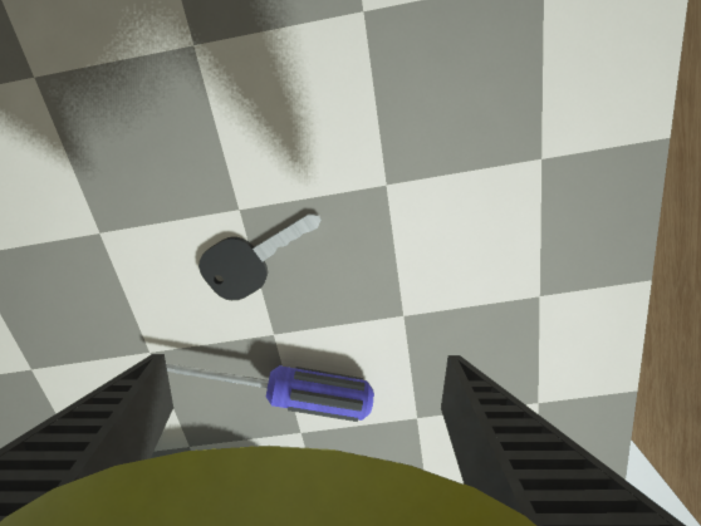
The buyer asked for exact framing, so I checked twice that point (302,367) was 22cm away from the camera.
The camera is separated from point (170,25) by 16cm.
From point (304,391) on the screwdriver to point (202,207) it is 10cm.
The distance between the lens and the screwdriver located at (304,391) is 20cm.
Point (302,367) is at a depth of 22cm.
